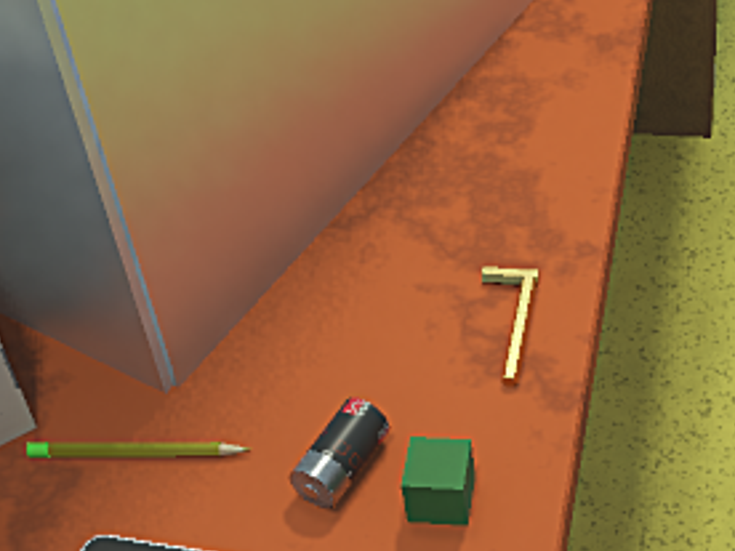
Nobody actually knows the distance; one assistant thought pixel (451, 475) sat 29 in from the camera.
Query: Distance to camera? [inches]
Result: Somewhere near 32 in.
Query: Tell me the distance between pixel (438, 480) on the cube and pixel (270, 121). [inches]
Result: Approximately 8.1 in.
